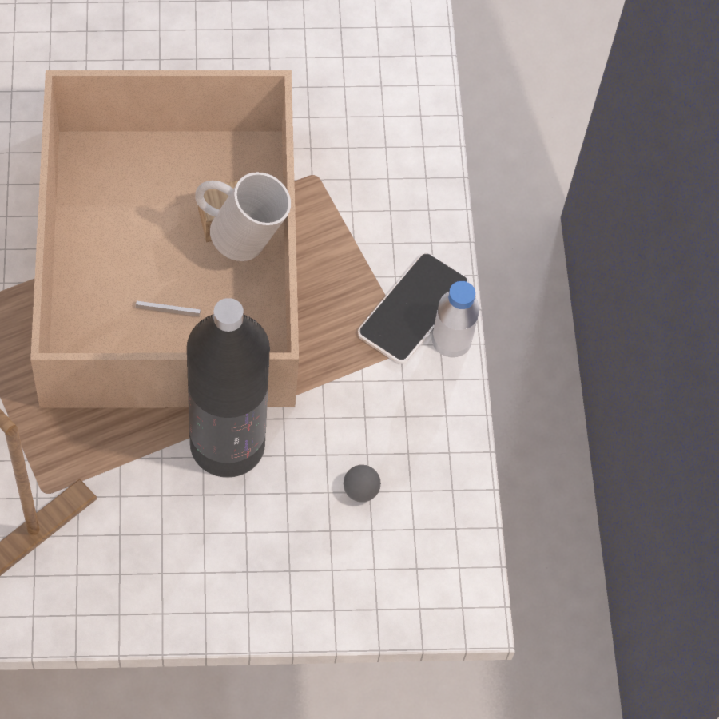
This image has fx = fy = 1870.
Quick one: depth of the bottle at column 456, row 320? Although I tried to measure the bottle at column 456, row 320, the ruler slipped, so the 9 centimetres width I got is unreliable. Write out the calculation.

True size ≈ 4.6 cm
Opposite edges: (437, 314), (475, 324)
Size in pixels = √((475 − 437)² + (324 − 314)²) = 39 px
Distance from the camera = focal length × true size / size in pixels = 1870 × 4.6 / 39 = 220.6 cm
